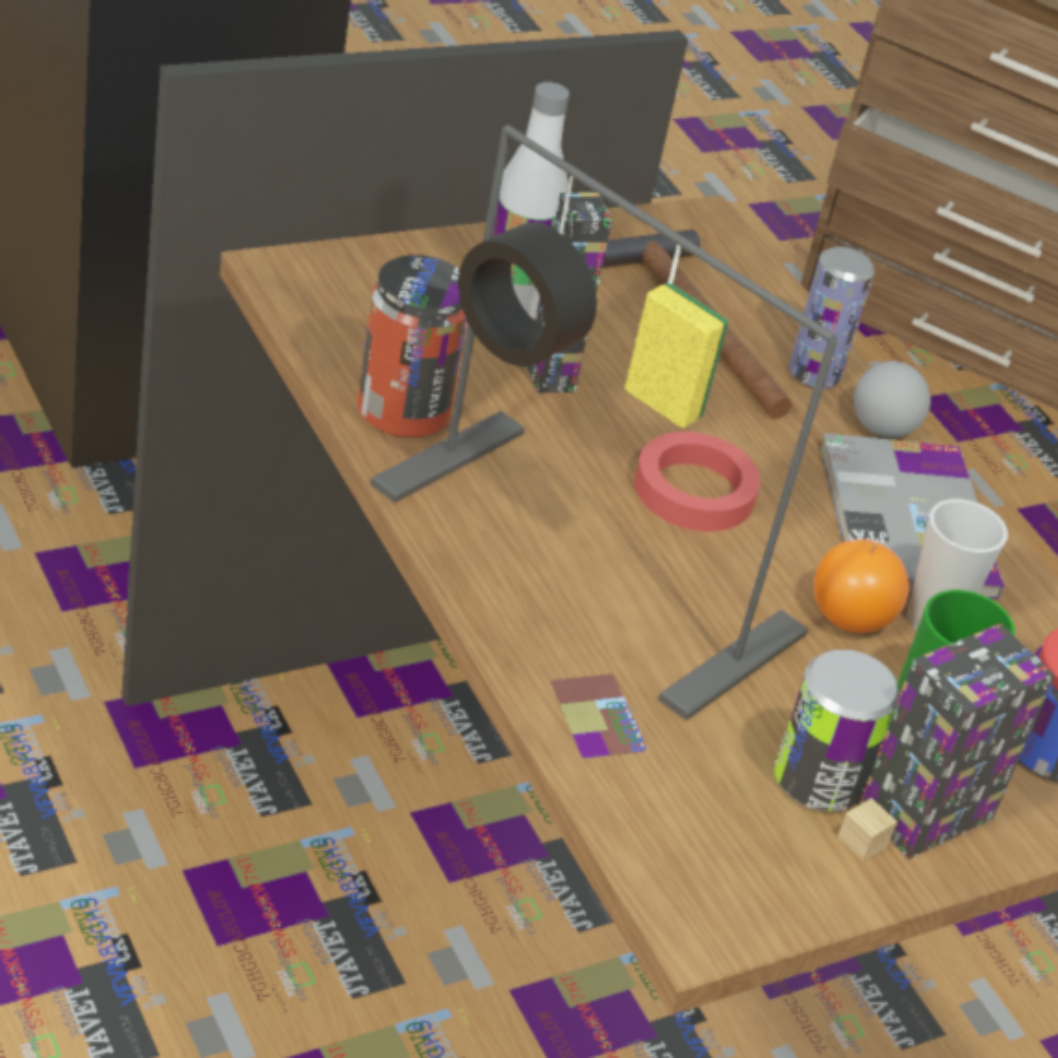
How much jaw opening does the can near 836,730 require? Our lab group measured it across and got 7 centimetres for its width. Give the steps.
Real span ≈ 7.0 cm, as given
So the width is 7.0 cm.
